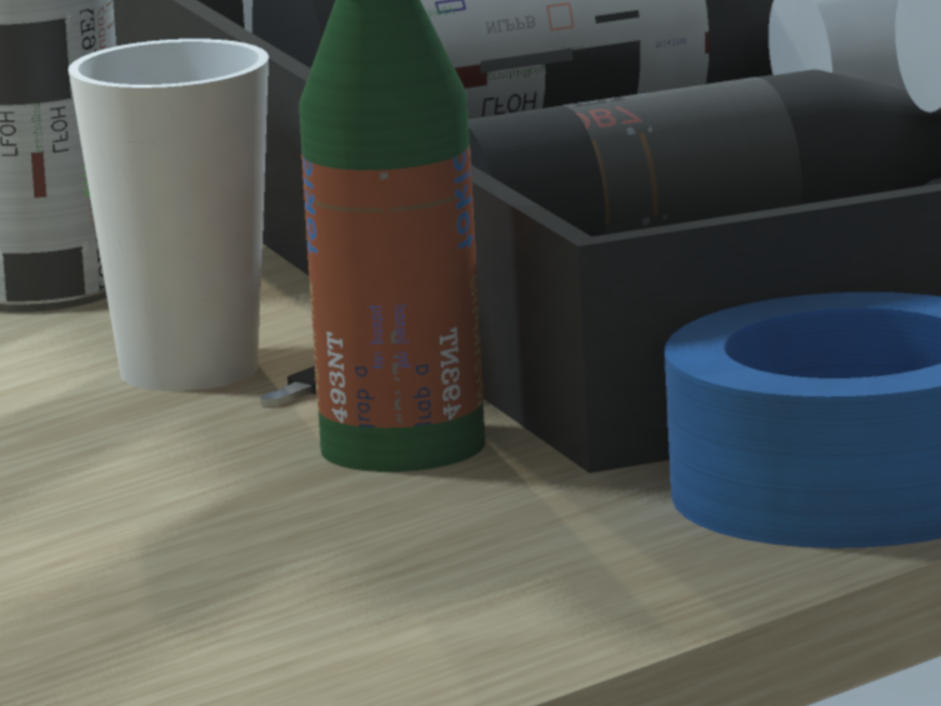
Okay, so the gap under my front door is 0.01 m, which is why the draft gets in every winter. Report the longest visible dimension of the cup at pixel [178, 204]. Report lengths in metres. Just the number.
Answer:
0.12
